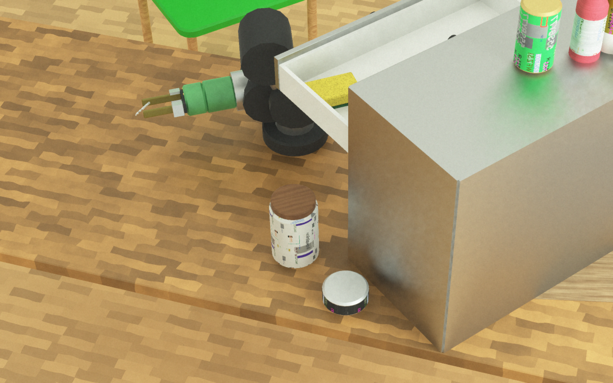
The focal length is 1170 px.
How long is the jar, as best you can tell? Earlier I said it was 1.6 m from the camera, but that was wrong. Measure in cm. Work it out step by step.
Distance from the camera ≈ 216.0 cm
Edges: (292, 184), (296, 267)
Span in the image = √((296 - 292)² + (267 - 184)²) = 83 px
Actual span = distance from the camera × span in the image / focal length = 216.0 × 83 / 1170 = 15.3 cm
